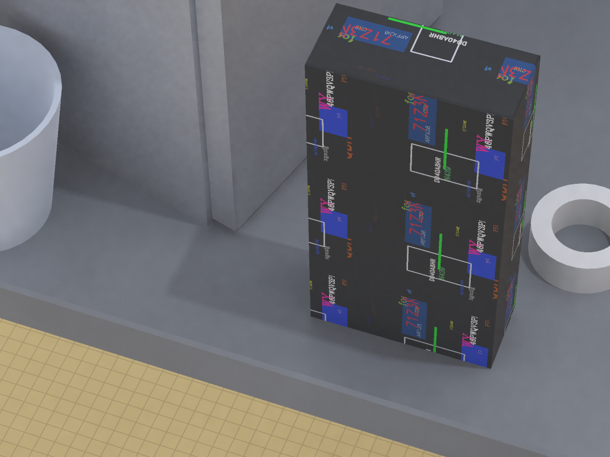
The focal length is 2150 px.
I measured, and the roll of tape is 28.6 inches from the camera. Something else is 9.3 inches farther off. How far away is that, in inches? 37.9
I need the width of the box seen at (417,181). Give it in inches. 2.7
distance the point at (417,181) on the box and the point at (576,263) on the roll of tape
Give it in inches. 3.7
